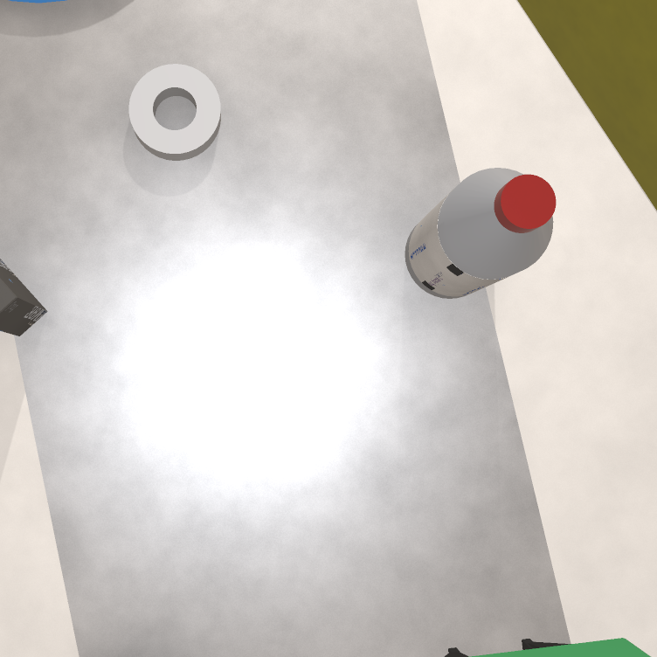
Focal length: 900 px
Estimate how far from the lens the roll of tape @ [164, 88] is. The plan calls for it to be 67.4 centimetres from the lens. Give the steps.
Actual size ≈ 6.6 cm
Opposite edges: (129, 112), (220, 112)
Size in the image = 220 - 129 = 91 px
Distance = focal length * actual size / size in the image = 900 * 6.6 / 91 = 65.3 cm
